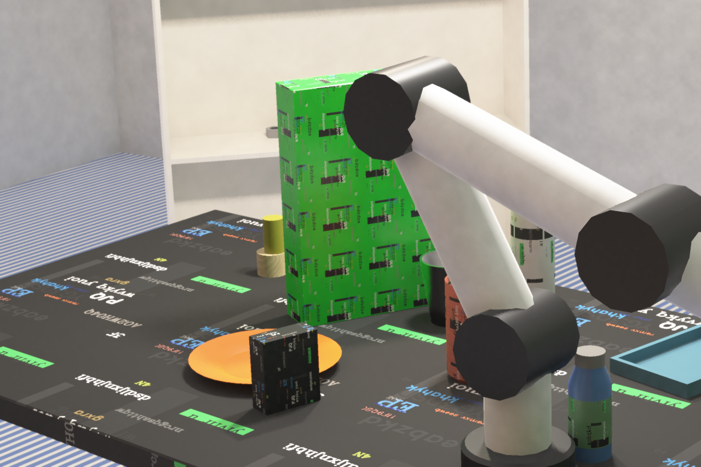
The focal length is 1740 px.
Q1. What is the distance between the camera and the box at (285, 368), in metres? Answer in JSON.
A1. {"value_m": 1.83}

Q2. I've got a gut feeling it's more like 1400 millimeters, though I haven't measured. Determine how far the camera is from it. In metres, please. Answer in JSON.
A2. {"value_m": 1.83}

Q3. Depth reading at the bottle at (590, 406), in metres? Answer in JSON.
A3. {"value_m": 1.67}

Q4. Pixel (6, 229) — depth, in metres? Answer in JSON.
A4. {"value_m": 5.2}

